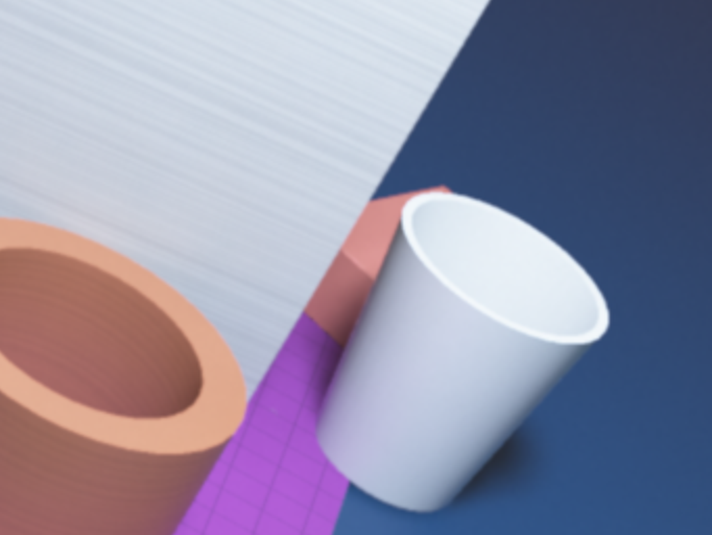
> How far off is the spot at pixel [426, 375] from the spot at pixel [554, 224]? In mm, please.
283
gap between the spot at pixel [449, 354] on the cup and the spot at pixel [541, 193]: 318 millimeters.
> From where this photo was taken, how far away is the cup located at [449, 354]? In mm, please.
924
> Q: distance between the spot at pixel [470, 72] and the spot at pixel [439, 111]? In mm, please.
59
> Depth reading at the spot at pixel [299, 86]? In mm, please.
877
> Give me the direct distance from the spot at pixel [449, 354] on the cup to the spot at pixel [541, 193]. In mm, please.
318
